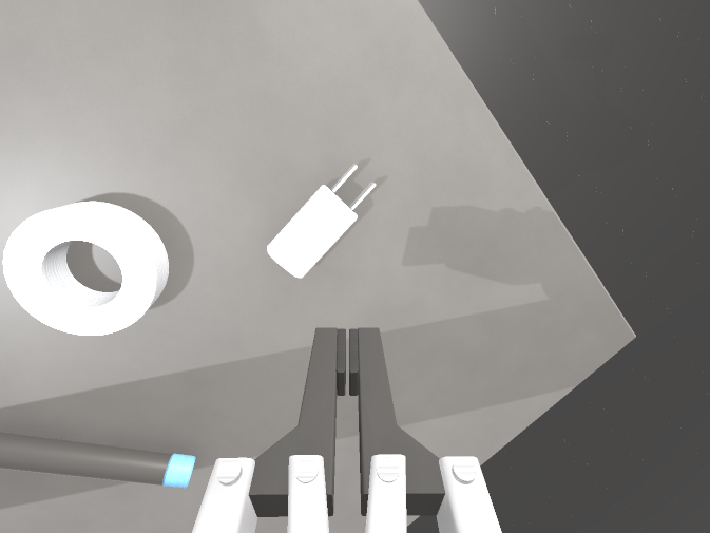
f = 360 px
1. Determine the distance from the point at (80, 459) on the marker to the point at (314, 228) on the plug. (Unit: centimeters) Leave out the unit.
17.8
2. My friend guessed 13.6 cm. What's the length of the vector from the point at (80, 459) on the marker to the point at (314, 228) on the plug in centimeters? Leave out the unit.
17.8
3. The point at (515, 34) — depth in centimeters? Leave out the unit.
99.4
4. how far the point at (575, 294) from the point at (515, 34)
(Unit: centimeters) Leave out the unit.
104.9
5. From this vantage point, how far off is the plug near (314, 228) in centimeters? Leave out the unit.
17.1
